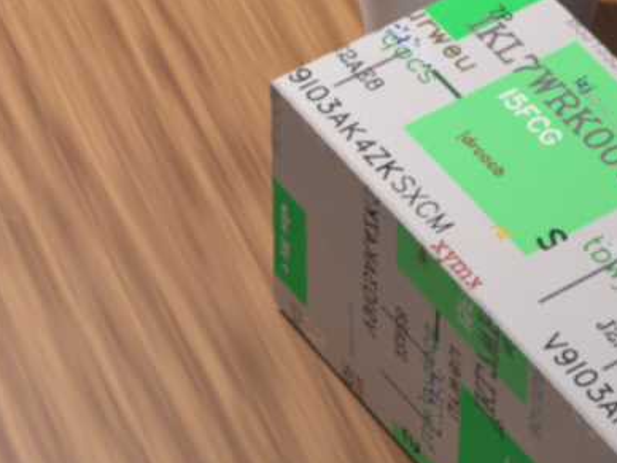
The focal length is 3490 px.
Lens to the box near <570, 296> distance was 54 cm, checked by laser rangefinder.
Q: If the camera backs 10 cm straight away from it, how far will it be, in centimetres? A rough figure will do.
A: 64 cm
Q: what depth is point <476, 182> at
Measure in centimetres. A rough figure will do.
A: 56 cm
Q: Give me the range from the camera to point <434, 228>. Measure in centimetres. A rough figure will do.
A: 55 cm
